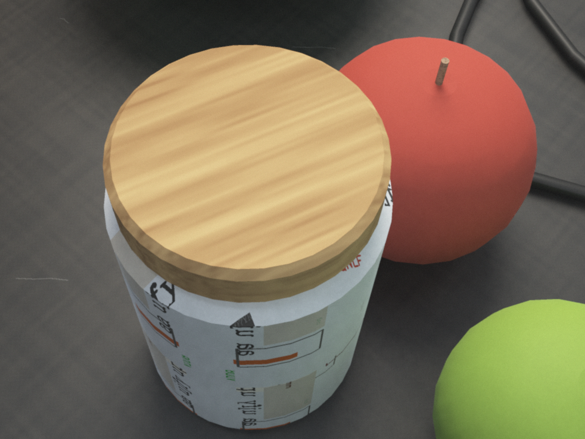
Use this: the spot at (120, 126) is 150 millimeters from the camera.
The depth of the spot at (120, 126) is 150 millimeters.
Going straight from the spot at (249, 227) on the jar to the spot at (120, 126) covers 35 millimeters.
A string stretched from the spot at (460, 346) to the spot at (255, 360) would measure 58 millimeters.
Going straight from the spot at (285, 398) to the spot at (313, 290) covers 53 millimeters.
